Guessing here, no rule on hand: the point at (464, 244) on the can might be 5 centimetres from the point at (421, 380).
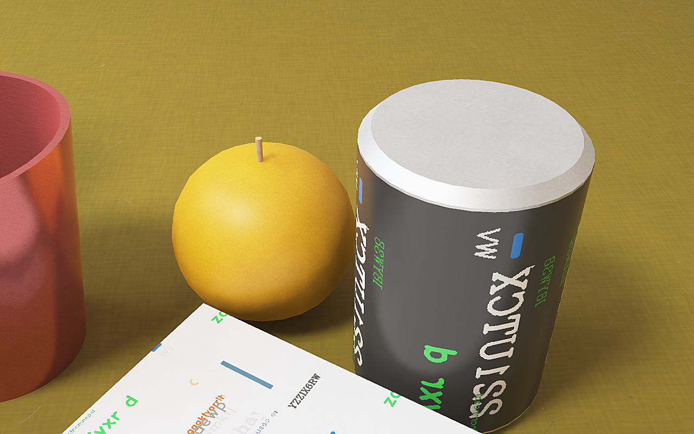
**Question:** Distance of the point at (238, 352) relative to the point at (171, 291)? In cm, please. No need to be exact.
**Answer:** 8 centimetres.

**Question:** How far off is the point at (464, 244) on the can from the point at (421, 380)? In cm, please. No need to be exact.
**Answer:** 6 centimetres.

